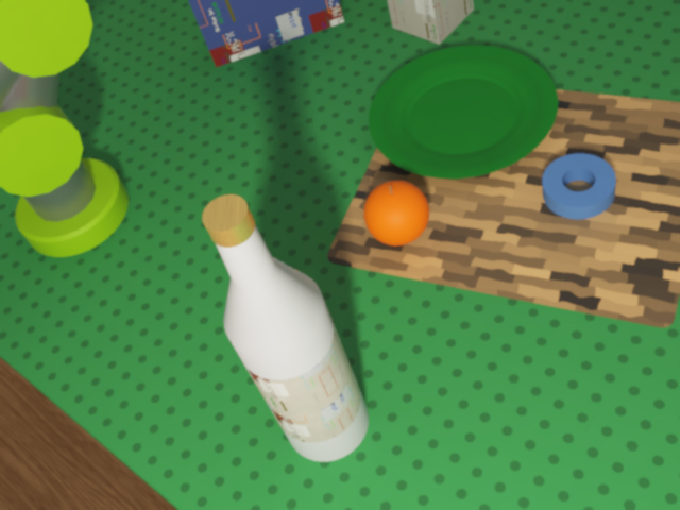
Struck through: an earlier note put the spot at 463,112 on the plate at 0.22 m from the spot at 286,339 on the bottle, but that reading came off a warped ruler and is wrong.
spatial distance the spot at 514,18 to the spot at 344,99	0.23 m
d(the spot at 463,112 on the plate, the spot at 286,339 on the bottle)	0.46 m
